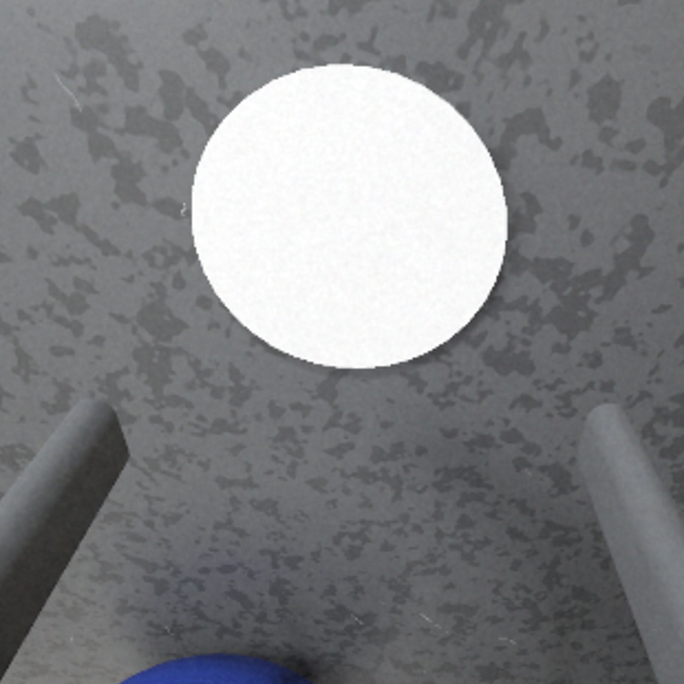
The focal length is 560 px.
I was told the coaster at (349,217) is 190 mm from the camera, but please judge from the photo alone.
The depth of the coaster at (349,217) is 172 mm.
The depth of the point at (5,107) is 169 mm.
